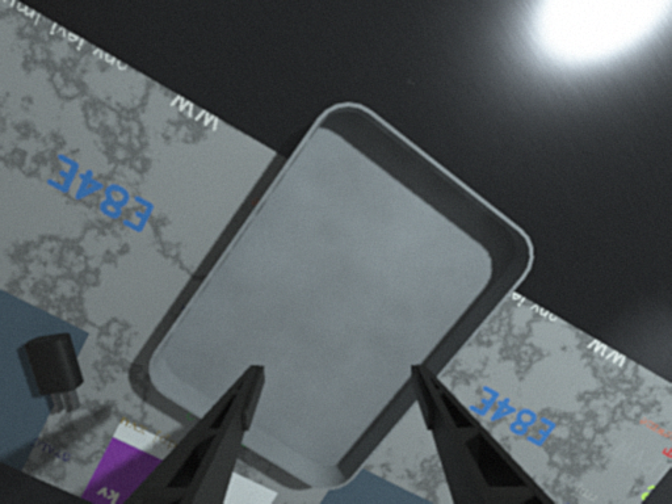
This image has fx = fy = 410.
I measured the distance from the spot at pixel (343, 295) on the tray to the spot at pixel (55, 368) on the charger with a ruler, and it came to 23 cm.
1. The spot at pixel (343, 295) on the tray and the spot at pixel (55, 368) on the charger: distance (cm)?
It comes to 23 cm.
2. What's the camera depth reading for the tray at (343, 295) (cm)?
The camera is 32.3 cm from the tray at (343, 295).
